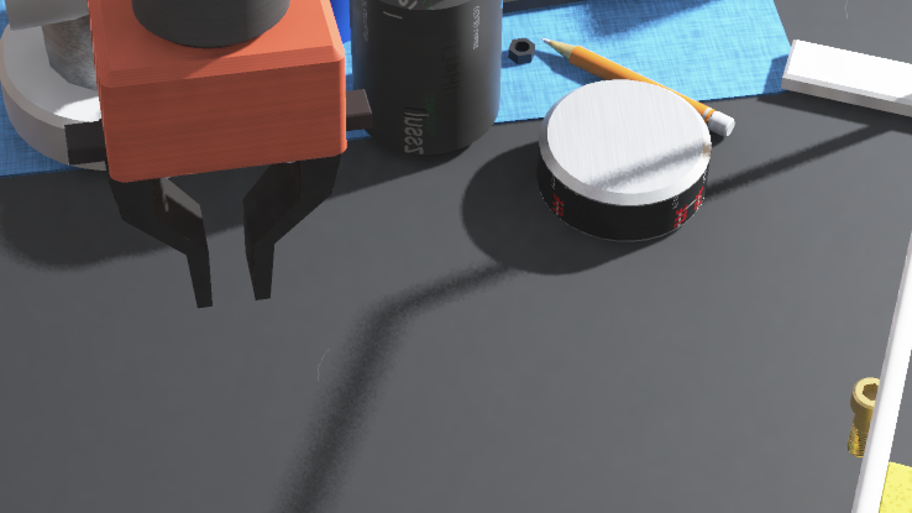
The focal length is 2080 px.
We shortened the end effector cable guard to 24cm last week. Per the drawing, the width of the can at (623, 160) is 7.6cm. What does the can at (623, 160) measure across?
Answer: The physical width of the can at (623, 160) comes out to 7.6cm.
